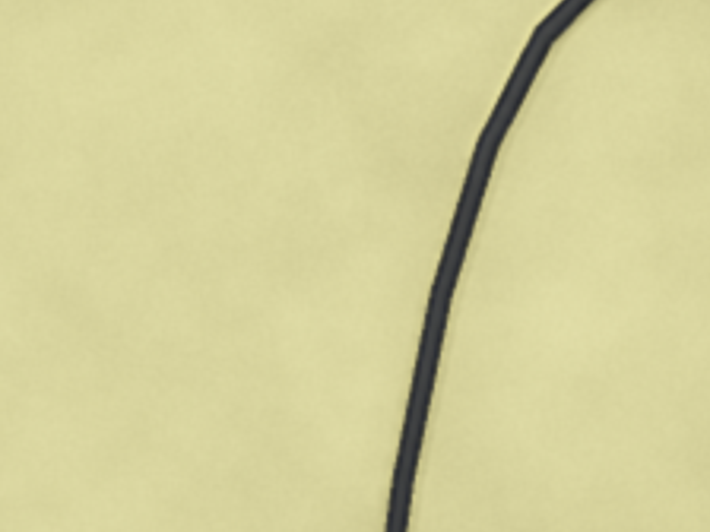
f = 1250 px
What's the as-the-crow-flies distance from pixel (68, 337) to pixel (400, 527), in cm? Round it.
8cm
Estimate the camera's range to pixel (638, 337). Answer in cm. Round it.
26cm
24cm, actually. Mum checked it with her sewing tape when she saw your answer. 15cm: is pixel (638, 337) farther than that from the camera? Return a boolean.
True
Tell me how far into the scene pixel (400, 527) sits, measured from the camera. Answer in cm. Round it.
25cm
